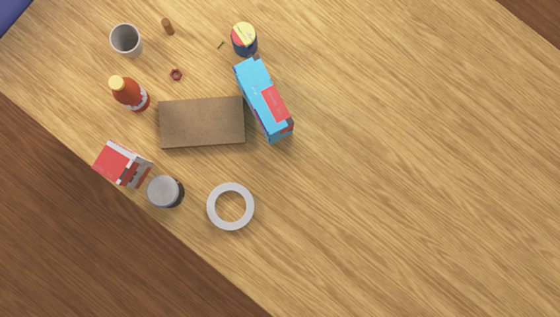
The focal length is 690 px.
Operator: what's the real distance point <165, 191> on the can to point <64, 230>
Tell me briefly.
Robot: Somewhere around 1.1 m.
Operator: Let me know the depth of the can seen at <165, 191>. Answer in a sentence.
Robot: Its depth is about 1.6 m.
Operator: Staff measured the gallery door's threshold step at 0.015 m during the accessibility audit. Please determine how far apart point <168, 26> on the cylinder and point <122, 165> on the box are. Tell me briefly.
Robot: 0.4 m or so.
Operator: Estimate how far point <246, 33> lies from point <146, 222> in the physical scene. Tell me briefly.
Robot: roughly 1.1 m
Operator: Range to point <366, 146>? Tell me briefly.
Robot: Roughly 1.7 m from the viewpoint.
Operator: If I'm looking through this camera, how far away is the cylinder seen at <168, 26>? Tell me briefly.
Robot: Approximately 1.6 m.
